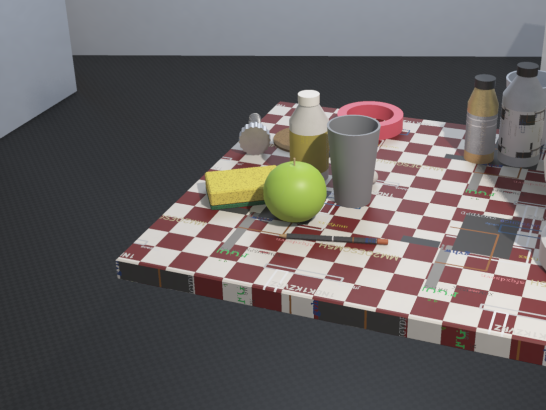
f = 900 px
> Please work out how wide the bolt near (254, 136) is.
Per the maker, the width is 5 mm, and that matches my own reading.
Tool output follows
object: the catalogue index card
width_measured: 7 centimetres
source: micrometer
It looks closer to 5 centimetres, so I'd double-check that 5 mm.
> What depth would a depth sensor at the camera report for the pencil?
113.3 centimetres or so.
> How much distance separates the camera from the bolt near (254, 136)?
Somewhere near 135.5 centimetres.
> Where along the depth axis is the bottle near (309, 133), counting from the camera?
Roughly 124.4 centimetres.
